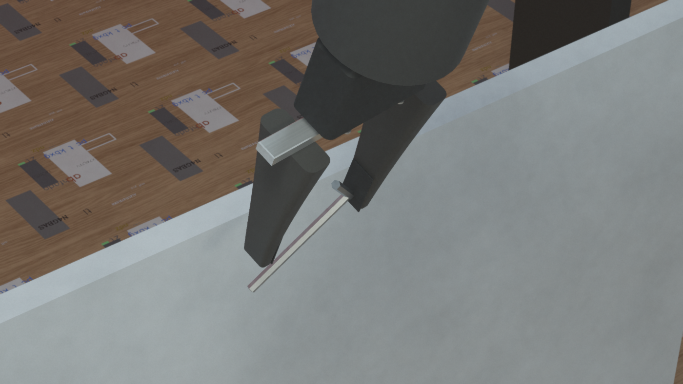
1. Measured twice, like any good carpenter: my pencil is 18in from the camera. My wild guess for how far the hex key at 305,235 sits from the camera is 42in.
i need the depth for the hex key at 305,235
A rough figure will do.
around 38in
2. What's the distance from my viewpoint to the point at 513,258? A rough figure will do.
around 50in
